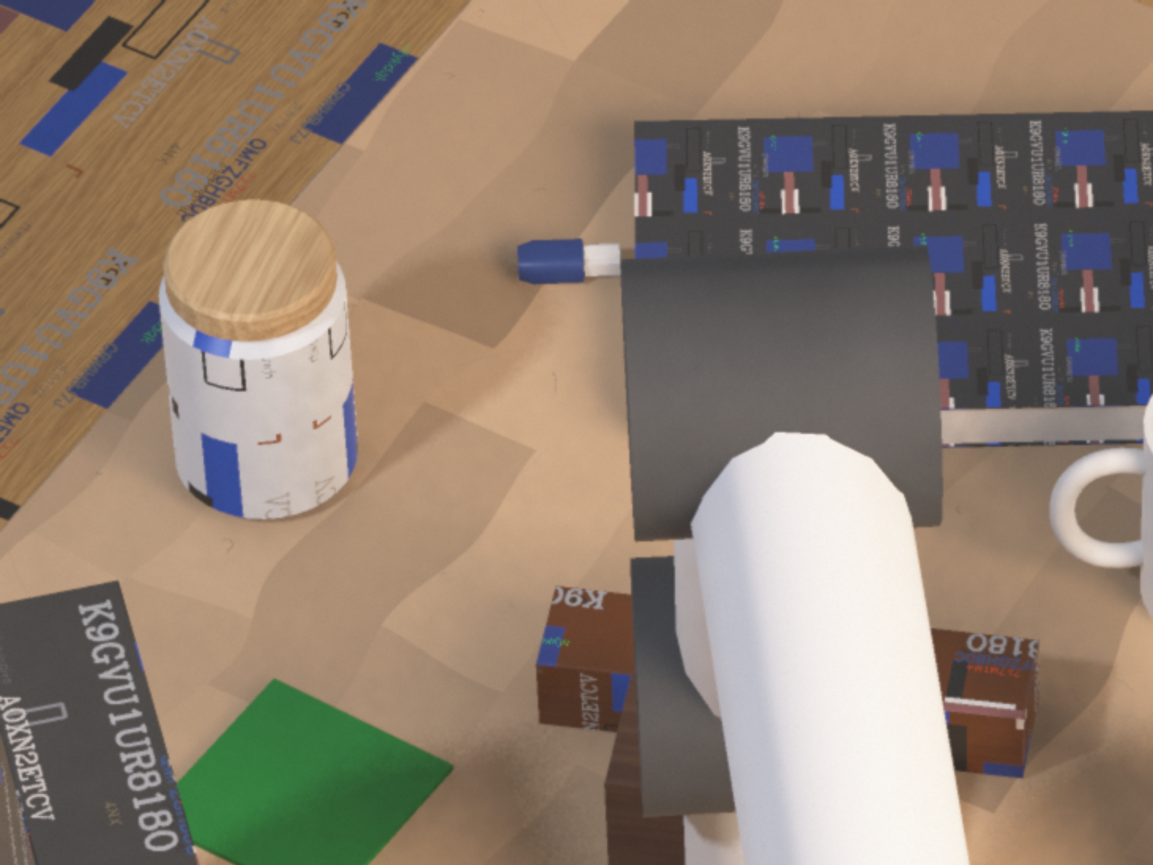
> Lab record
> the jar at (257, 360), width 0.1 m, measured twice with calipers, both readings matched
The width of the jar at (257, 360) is 0.1 m.
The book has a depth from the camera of 4.77 m.
